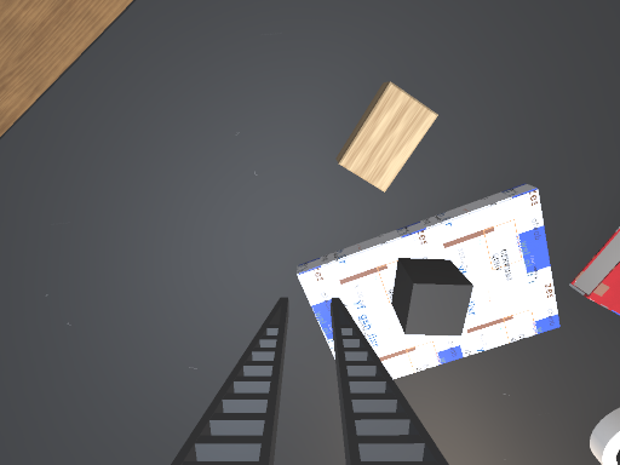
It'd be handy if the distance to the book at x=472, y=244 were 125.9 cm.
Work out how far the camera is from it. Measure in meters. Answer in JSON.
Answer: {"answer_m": 0.272}
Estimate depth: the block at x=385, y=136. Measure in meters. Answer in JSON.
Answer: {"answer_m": 0.233}
